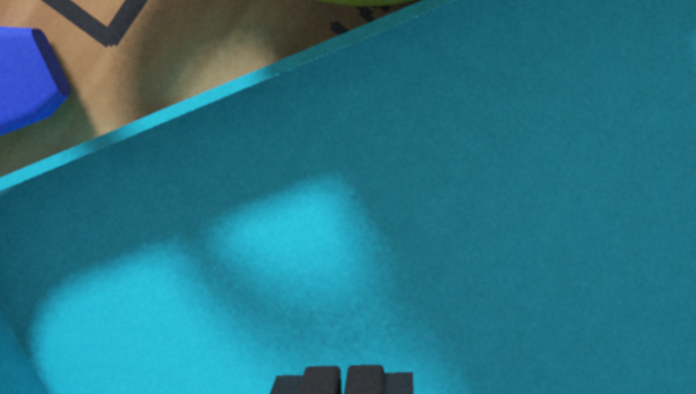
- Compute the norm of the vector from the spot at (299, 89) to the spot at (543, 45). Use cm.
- roughly 5 centimetres
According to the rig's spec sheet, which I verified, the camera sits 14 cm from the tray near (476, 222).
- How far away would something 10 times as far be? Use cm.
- 140 centimetres
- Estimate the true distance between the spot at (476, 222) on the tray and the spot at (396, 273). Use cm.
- roughly 2 centimetres
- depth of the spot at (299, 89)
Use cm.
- roughly 13.5 centimetres
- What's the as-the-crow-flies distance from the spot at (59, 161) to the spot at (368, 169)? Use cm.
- roughly 5.8 centimetres
